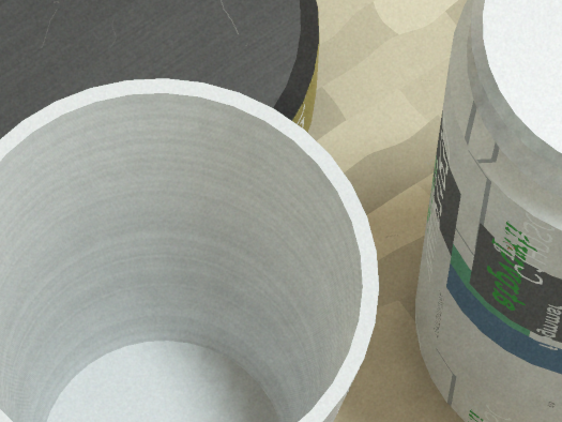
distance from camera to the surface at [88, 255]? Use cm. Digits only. 73
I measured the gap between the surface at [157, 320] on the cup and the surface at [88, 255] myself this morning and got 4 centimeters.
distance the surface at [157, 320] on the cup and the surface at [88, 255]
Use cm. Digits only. 4
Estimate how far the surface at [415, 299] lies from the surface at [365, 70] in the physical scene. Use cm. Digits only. 6
